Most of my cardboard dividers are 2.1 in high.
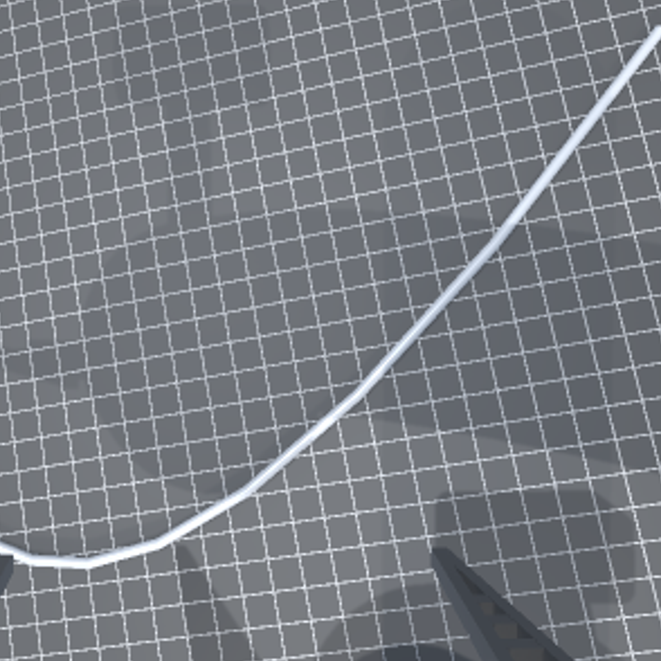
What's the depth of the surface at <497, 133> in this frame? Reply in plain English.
The surface at <497, 133> sits 9.8 in from the camera.
